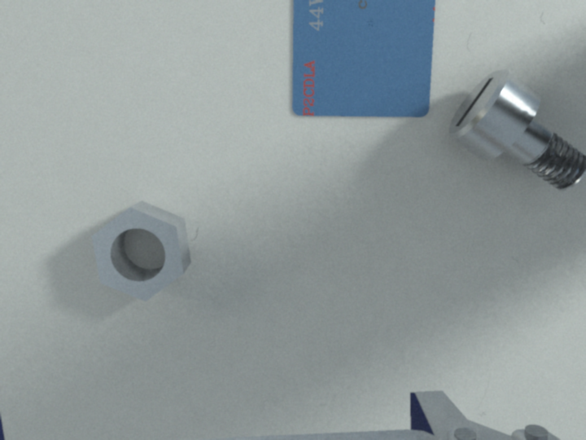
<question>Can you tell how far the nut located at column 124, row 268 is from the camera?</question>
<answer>About 20.3cm</answer>
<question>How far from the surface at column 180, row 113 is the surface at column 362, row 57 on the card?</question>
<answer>About 7.4cm</answer>
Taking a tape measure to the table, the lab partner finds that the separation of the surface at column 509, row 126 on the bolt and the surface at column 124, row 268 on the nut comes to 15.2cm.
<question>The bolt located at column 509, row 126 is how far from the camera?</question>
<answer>About 17.7cm</answer>
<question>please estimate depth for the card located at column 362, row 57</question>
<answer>About 20cm</answer>
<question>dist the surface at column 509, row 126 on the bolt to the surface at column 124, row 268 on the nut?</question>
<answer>15.2cm</answer>
